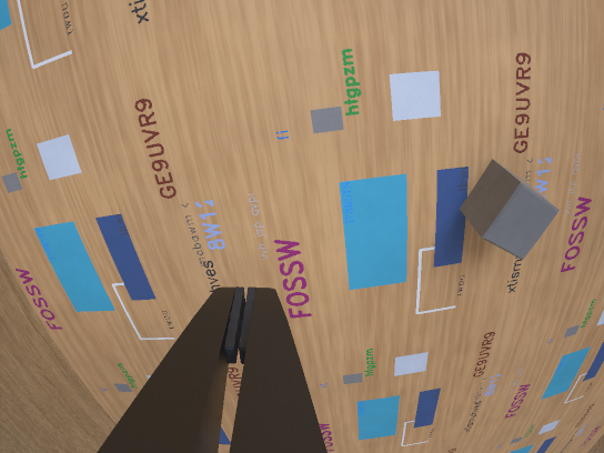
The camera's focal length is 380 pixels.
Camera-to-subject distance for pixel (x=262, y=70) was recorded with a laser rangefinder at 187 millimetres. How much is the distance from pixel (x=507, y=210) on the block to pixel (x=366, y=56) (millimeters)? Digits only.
112

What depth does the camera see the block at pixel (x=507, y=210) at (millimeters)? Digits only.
187

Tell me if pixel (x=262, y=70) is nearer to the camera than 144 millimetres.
no

